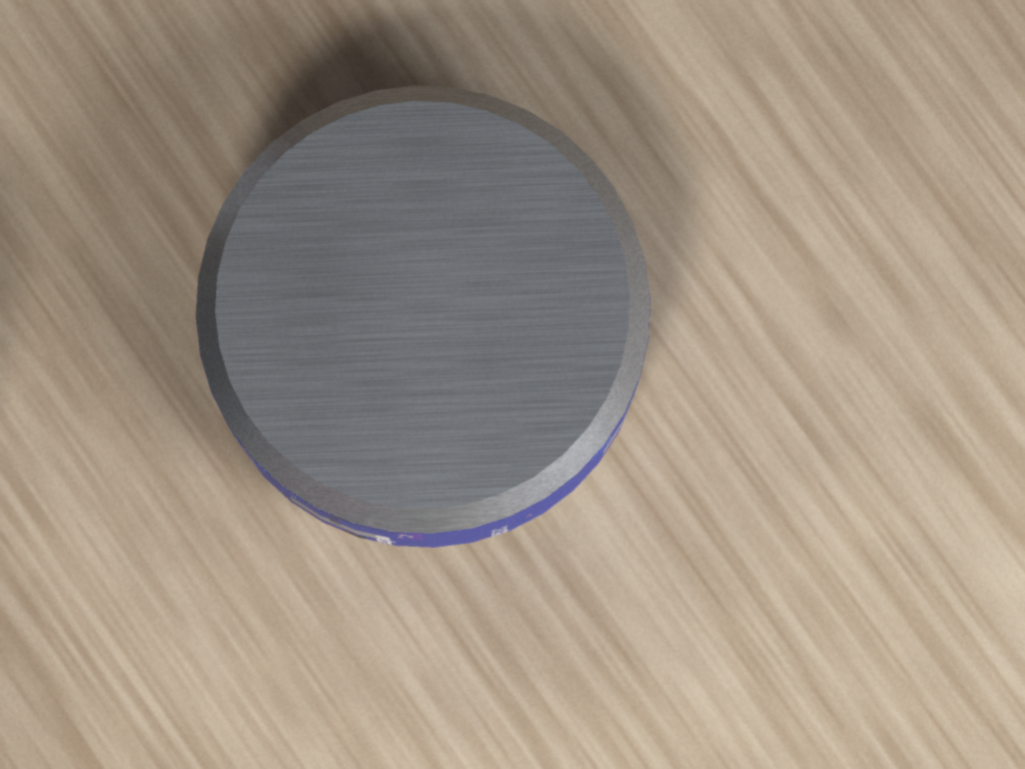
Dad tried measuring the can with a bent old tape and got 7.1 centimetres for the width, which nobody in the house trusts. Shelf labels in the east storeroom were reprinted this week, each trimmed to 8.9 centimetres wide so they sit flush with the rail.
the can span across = 8.4 centimetres.
